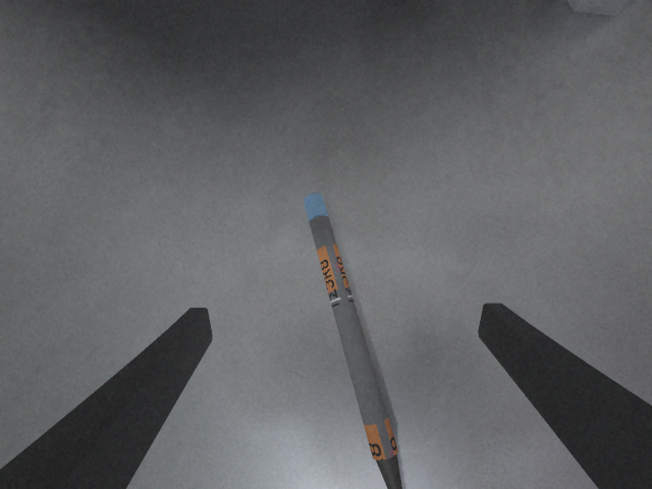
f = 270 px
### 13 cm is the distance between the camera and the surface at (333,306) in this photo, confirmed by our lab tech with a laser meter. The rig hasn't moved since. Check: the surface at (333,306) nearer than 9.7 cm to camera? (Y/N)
N.

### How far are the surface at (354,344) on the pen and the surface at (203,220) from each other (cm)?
11.6 cm.

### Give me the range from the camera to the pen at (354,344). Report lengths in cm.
12.1 cm.

